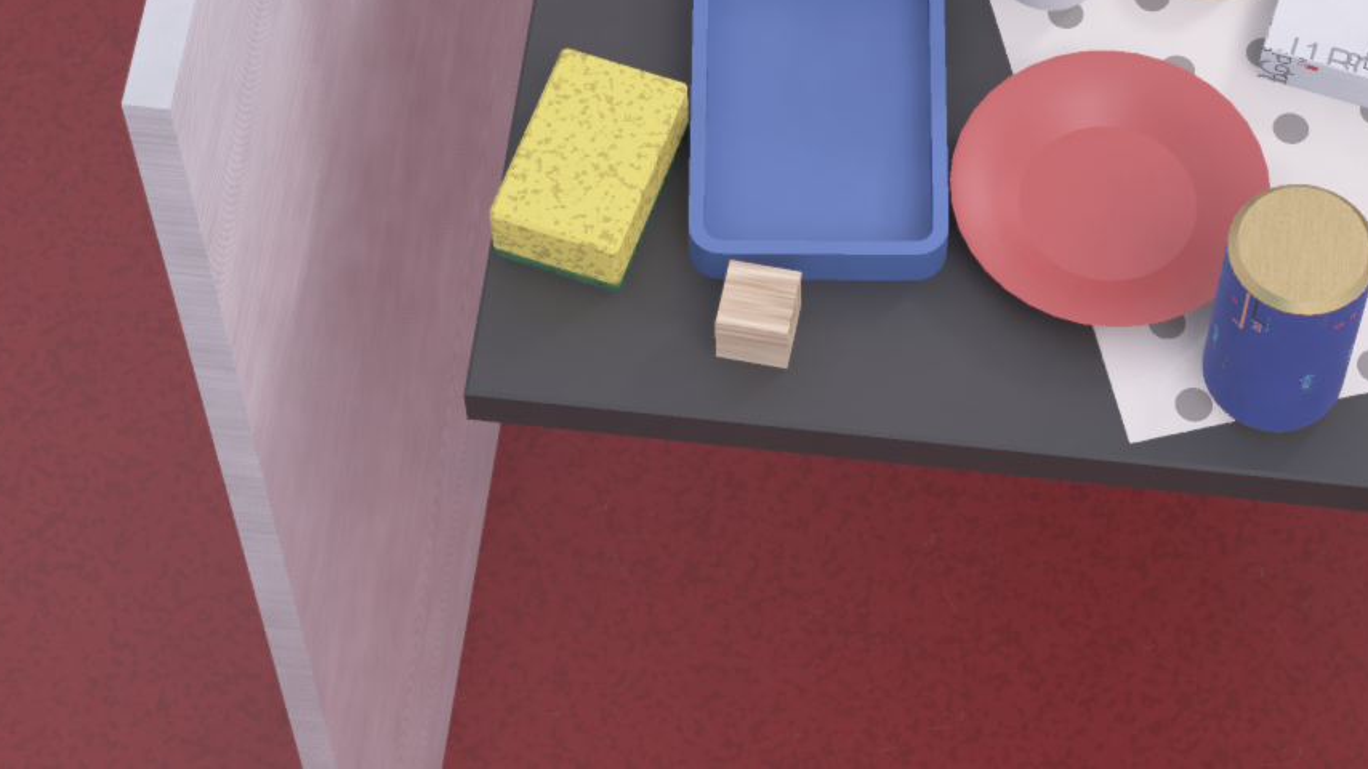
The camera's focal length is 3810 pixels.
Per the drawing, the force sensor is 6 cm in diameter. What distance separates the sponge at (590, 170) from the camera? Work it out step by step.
Physical span ≈ 10.5 cm
Opposite edges: (546, 270), (632, 68)
Apparent span = √((632 - 546)² + (270 - 68)²) = 220 px
Distance = focal length · physical span / apparent span = 3810 · 10.5 / 220 = 181.8 cm
